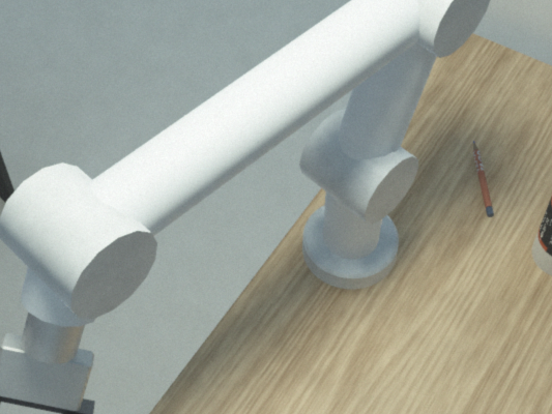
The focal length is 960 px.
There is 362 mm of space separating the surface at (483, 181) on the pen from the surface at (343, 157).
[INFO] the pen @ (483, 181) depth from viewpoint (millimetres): 1495
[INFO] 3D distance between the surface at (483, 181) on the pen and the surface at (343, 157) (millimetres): 362
